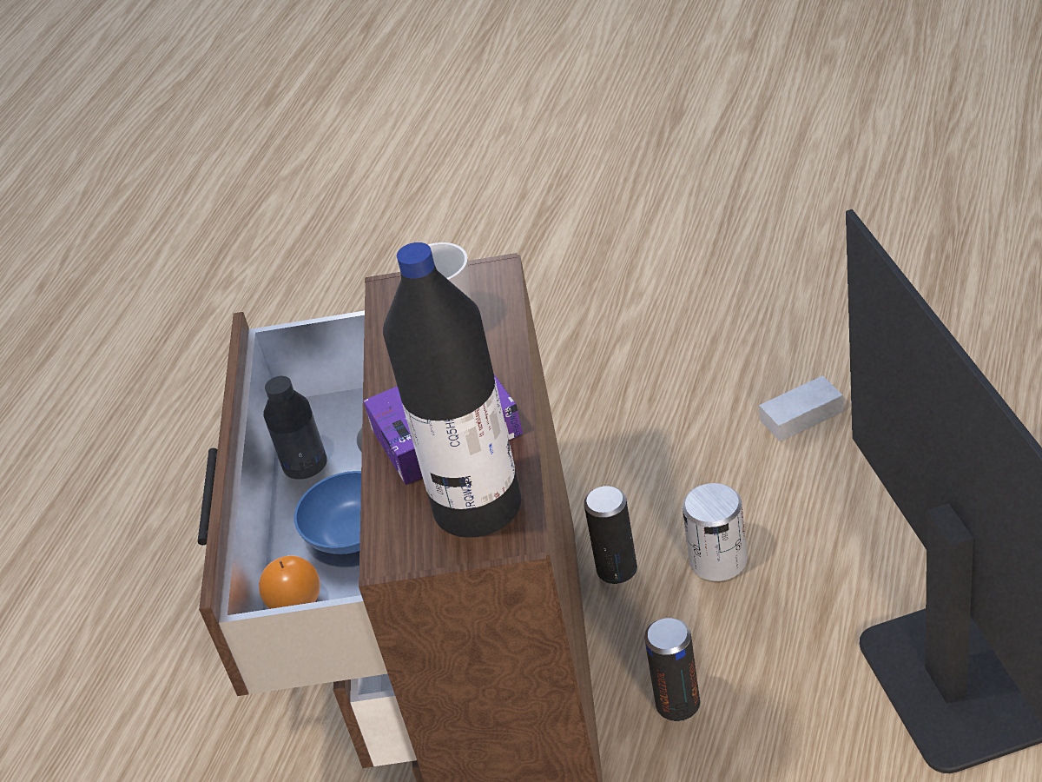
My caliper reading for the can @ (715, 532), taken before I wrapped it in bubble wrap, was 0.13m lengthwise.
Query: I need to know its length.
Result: 0.13m
